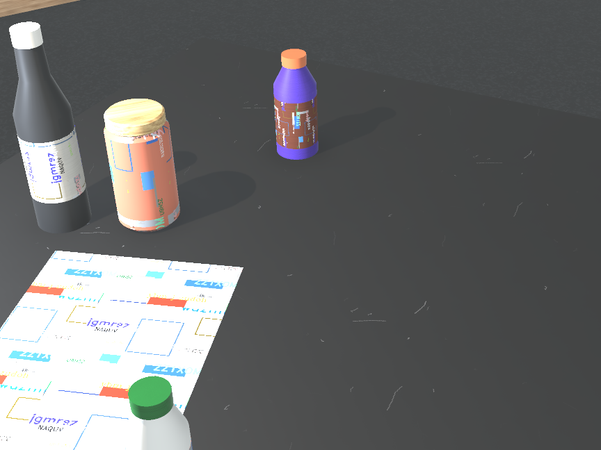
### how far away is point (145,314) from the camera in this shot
93.2 centimeters

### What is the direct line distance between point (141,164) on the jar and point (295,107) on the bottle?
22.7 centimeters

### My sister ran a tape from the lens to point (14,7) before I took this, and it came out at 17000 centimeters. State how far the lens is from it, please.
That 17000 centimeters doesn't fit this picture. I'd estimate 368.9 centimeters.

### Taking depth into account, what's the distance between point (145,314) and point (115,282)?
6.6 centimeters

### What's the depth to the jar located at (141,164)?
99.8 centimeters

